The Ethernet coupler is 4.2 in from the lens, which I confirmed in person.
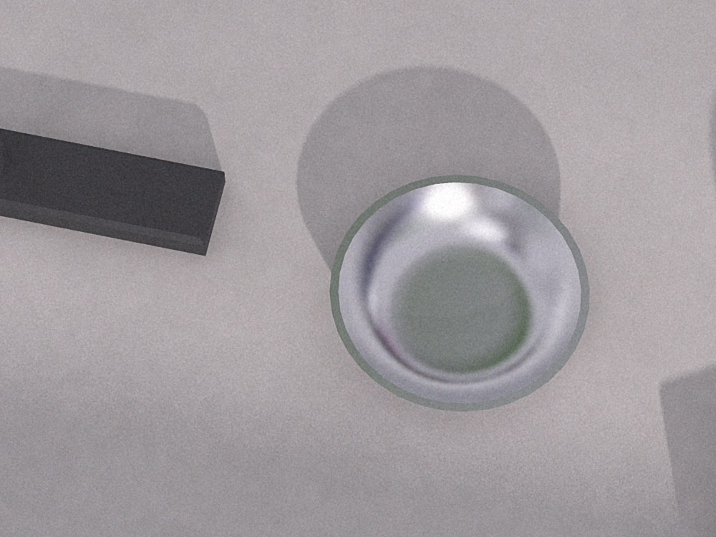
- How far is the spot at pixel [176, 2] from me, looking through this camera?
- Approximately 34.5 in
